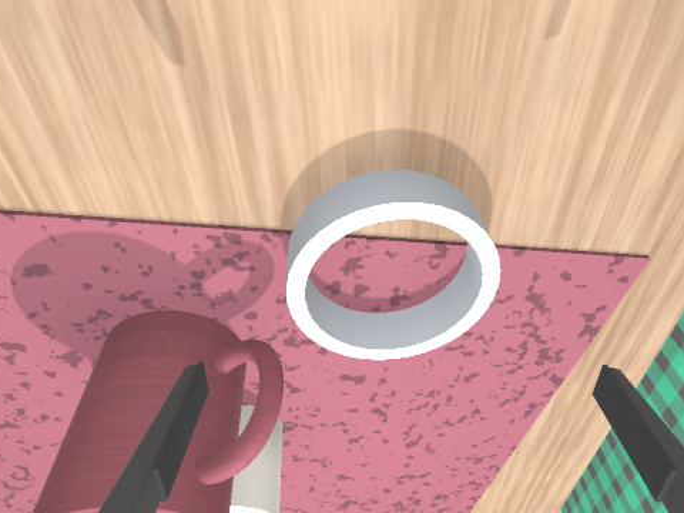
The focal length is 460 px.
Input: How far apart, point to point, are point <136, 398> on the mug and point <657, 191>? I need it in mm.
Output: About 242 millimetres.
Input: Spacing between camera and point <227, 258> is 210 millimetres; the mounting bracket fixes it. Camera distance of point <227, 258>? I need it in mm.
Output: 210 millimetres.
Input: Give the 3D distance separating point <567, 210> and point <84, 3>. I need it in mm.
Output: About 200 millimetres.
